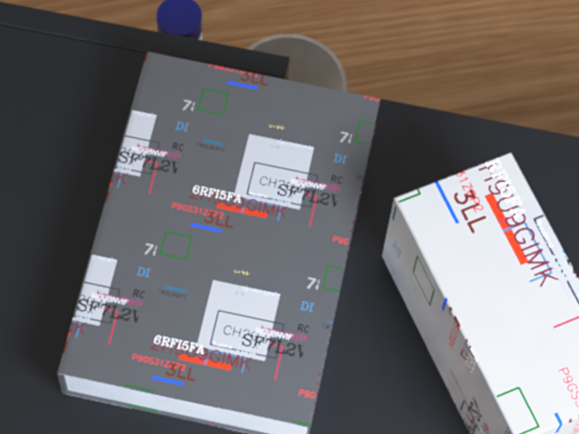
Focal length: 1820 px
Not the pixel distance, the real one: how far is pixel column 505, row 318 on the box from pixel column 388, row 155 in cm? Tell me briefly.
Somewhere around 14.9 centimeters.
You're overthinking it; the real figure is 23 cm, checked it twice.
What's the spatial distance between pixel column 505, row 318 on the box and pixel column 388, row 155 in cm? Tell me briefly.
23 centimeters
